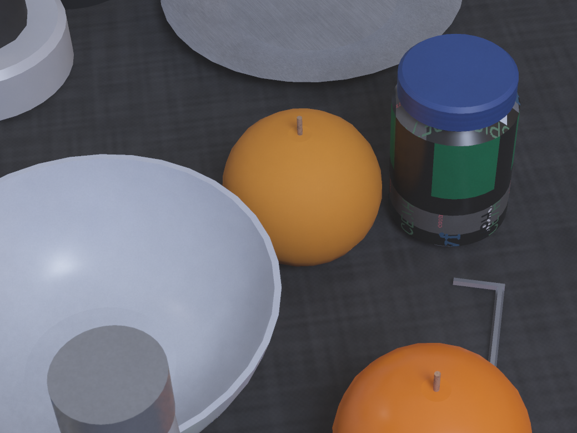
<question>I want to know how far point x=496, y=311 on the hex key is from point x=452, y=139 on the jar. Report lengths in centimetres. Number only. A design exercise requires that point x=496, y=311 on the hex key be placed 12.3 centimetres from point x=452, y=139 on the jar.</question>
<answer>8.8</answer>
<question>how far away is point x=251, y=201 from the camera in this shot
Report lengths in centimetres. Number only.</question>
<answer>60.1</answer>
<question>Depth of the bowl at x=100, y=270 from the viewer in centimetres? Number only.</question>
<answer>63.1</answer>
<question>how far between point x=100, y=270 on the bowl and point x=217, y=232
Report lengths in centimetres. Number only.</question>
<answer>6.5</answer>
